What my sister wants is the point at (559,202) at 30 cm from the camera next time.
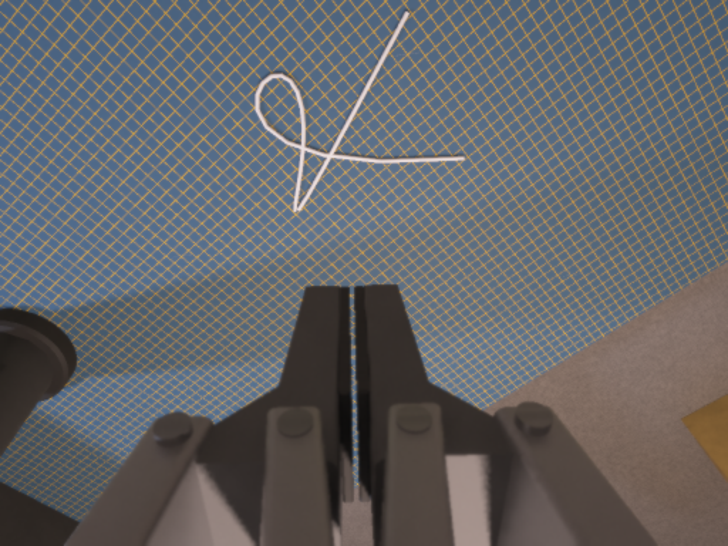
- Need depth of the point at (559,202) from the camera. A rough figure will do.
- around 40 cm
